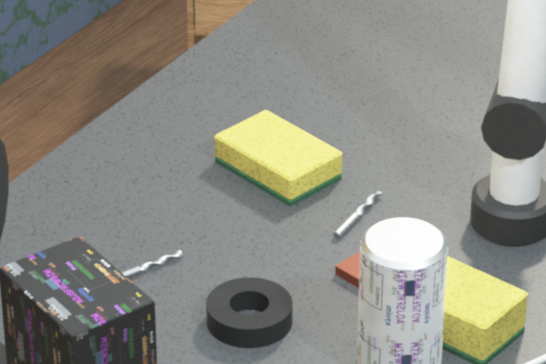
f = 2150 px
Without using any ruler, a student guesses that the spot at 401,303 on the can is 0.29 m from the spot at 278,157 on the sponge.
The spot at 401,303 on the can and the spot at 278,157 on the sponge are 0.31 m apart.
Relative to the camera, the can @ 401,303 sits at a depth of 1.61 m.
